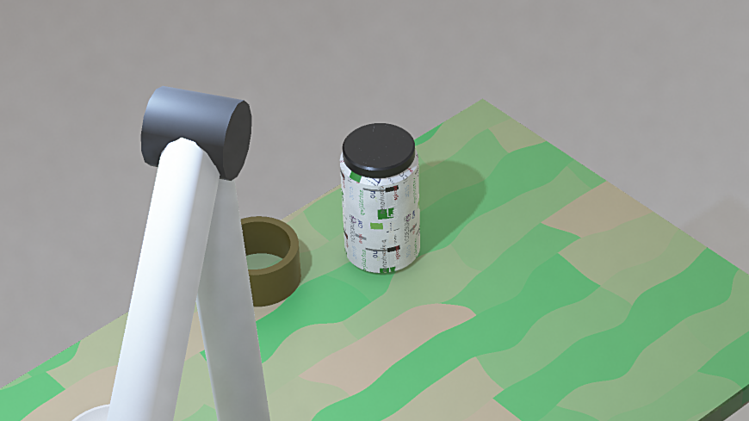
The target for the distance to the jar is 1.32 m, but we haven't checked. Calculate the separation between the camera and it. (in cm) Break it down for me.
Real span ≈ 16.4 cm
Opposite edges: (378, 123), (381, 272)
Span in pixels = √((381 - 378)² + (272 - 123)²) = 149 px
Focal length ≈ 2010 px
Distance from the camera = focal length · real span / span in pixels = 2010 · 16.4 / 149 = 221.2 cm
